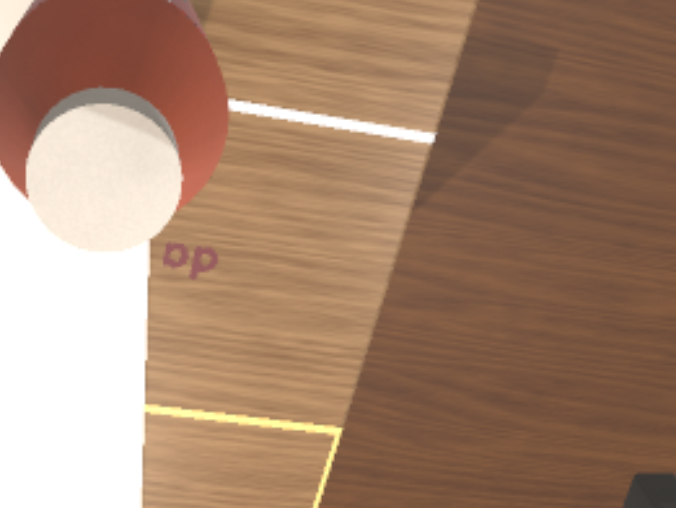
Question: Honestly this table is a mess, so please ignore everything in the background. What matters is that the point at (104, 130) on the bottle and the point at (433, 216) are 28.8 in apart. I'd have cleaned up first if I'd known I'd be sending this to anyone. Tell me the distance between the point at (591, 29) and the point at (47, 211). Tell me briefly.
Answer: I get 29.5 in.

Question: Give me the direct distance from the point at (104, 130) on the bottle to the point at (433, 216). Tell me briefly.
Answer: 28.8 in

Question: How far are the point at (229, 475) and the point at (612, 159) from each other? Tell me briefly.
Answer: 25.5 in

